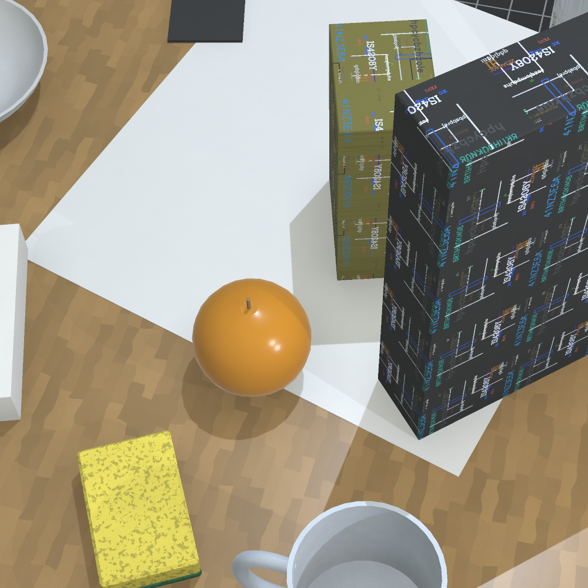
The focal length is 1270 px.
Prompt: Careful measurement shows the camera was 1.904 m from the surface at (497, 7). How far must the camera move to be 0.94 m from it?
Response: 0.964 m

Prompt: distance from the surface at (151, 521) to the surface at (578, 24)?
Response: About 0.333 m

